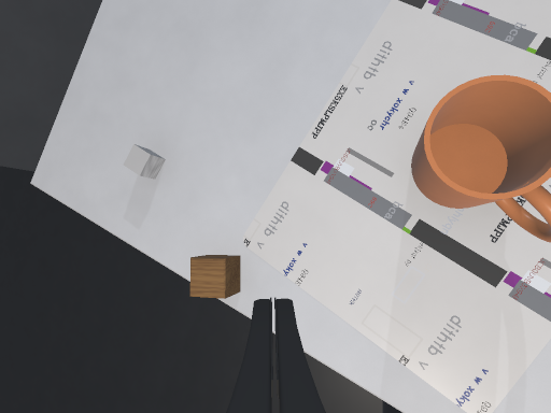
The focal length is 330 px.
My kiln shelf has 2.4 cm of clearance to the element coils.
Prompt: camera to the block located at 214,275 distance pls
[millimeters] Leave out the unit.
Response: 264

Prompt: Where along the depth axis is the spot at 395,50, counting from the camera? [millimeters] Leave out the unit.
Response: 264

